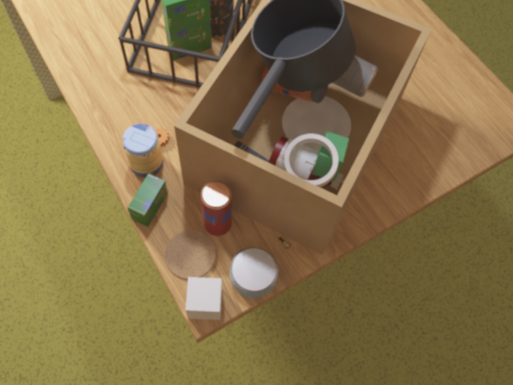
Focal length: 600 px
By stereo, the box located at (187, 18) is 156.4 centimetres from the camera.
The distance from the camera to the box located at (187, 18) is 156.4 centimetres.
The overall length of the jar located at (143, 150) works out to 12.6 centimetres.
